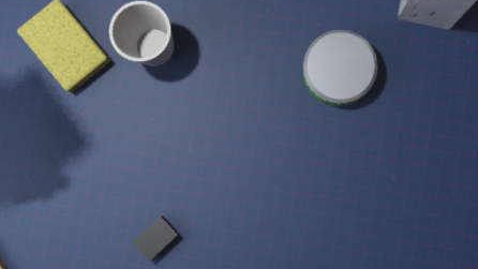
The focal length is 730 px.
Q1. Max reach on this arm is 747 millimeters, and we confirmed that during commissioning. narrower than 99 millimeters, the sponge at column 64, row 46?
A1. Yes

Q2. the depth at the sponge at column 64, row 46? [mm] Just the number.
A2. 846

